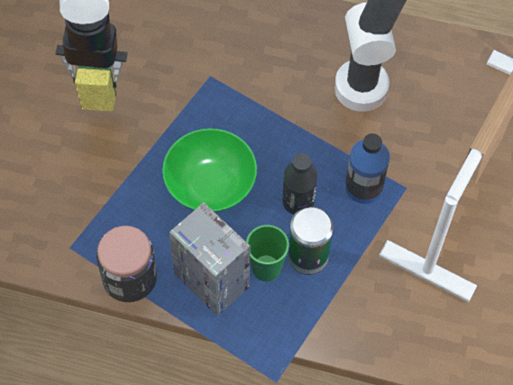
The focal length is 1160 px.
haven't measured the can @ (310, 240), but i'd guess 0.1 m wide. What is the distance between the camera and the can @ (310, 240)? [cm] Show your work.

Real size ≈ 6.4 cm
Edges: (289, 239), (330, 242)
Apparent size = sqrt((330 - 289)^2 + (242 - 239)^2) = 41 px
Distance = focal length * real size / apparent size = 1160 * 6.4 / 41 = 181.1 cm
